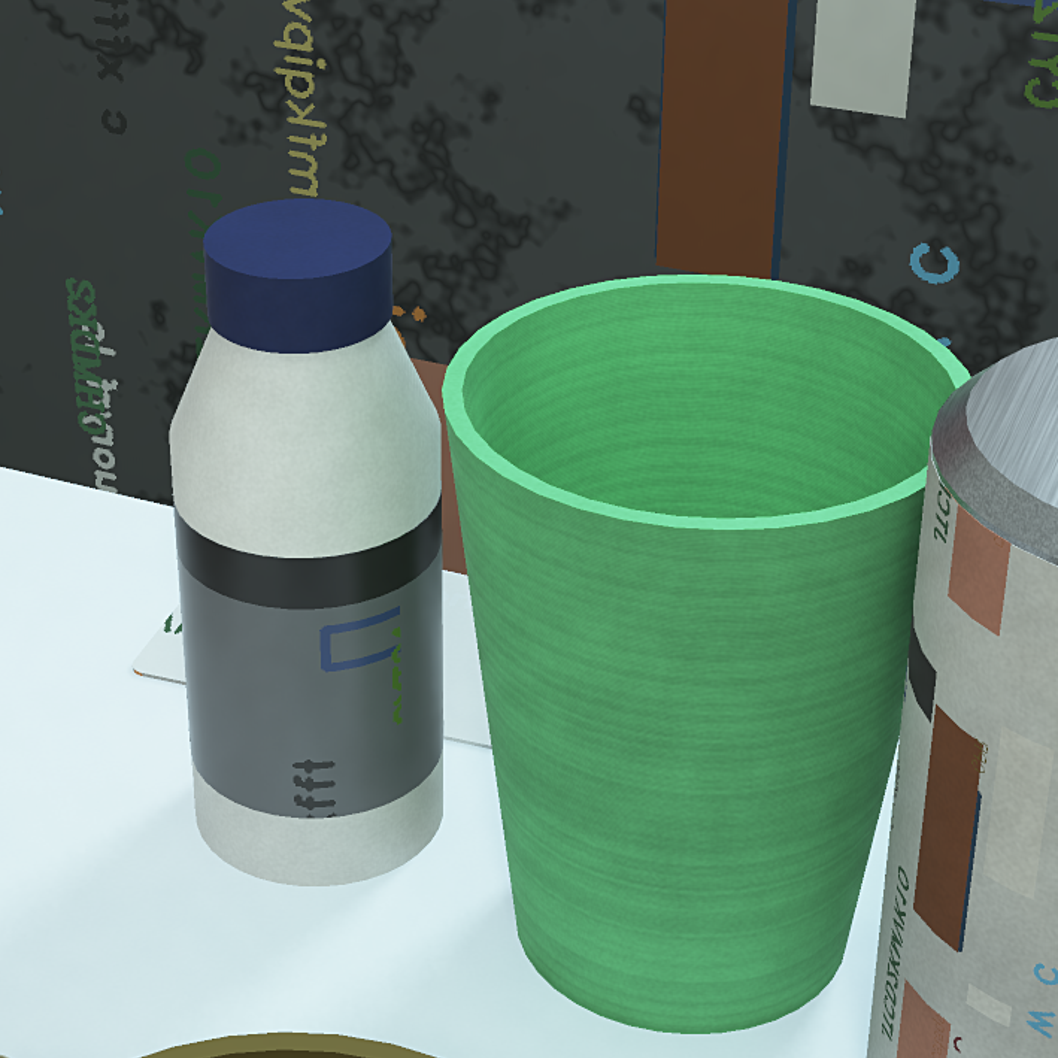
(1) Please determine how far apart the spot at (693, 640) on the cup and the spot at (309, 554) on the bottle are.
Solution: 7.4 cm
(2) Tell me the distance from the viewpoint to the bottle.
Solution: 41.5 cm
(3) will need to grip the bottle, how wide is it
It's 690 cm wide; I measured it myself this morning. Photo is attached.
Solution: 690 cm can't be right. It looks like about 4.4 cm.
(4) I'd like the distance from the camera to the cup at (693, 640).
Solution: 36.5 cm
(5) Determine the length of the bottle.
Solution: 11.9 cm
